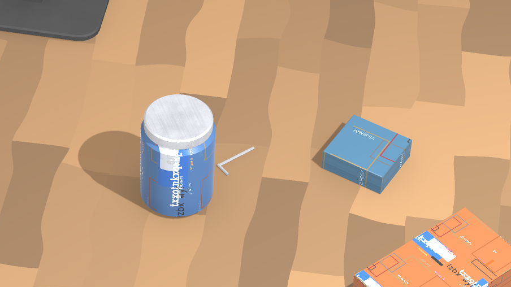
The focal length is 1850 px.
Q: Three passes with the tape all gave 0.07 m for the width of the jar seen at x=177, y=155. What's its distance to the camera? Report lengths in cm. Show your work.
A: Physical size = 7.0 cm, as given
Edges: (140, 154), (214, 157)
Apparent size = sqrt((214 - 140)^2 + (157 - 154)^2) = 74 px
Distance = focal length * physical size / apparent size = 1850 * 7.0 / 74 = 175.0 cm
